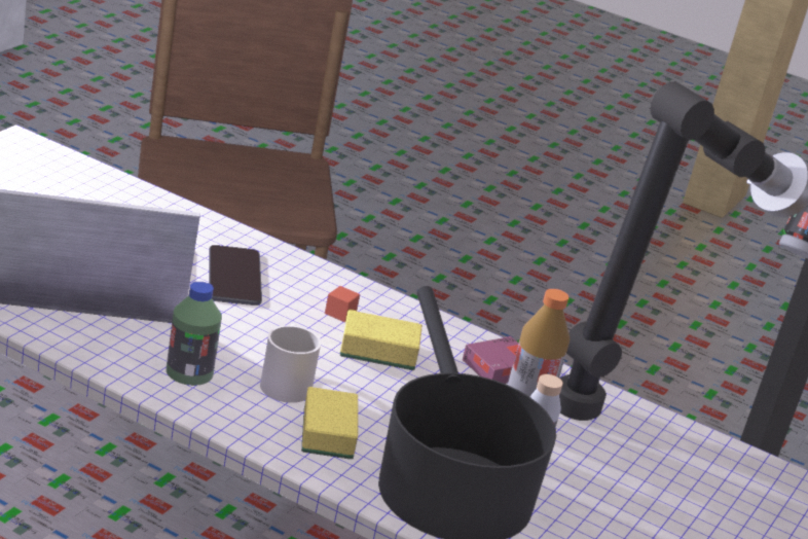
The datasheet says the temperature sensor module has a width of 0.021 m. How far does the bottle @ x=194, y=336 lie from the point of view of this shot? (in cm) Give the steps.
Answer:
Real size ≈ 13.8 cm
Endpoints: (187, 384), (202, 282)
Size in the image = √((202 - 187)² + (384 - 282)²) = 103 px
Focal length ≈ 1640 px
Depth = focal length × real size / size in the image = 1640 × 13.8 / 103 = 219.7 cm
